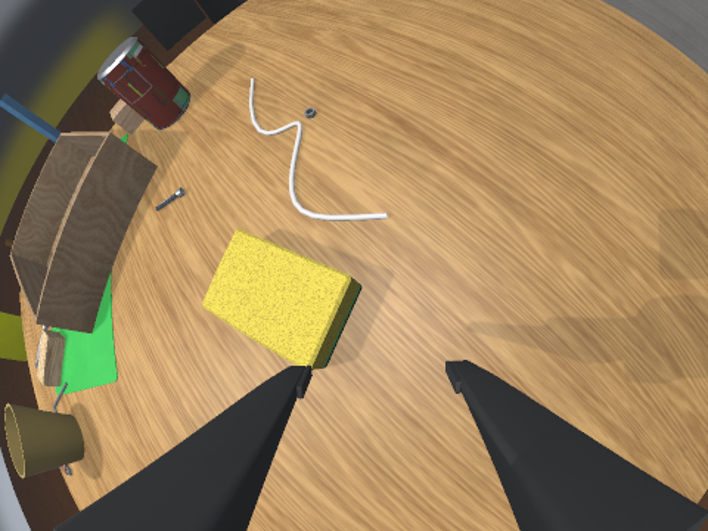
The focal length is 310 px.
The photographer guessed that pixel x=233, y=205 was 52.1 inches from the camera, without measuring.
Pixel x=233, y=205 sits 10.2 inches from the camera.
